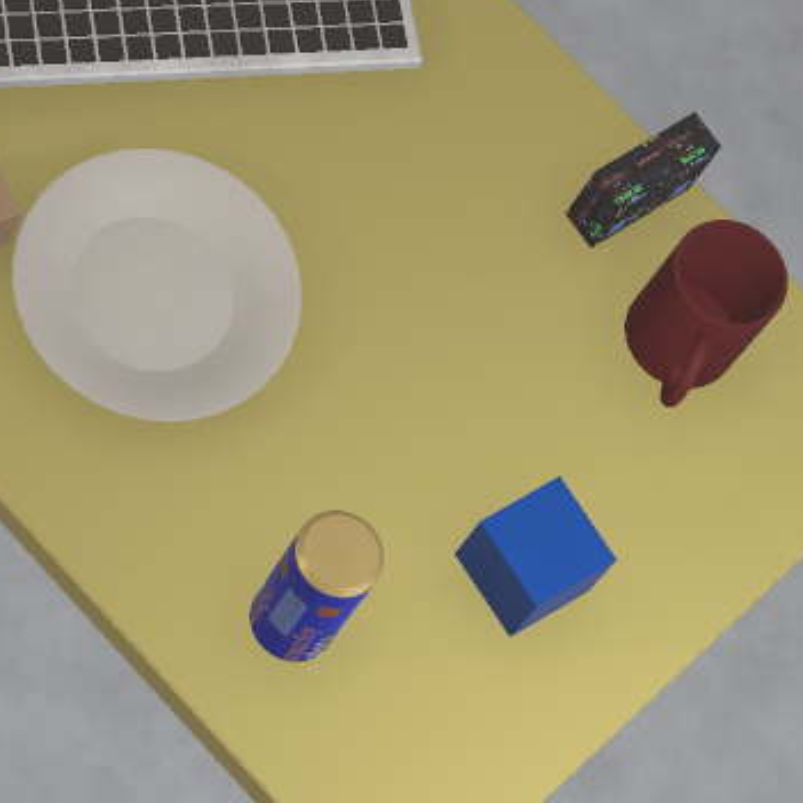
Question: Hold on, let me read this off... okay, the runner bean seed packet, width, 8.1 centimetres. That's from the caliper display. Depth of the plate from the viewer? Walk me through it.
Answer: Actual size: about 18.3 cm
Edge pixels: (14, 284), (300, 284)
Size in pixels = 300 - 14 = 286 px
Focal length: about 4100 px
Depth = focal length * actual size / size in pixels = 4100 * 18.3 / 286 = 262.3 cm
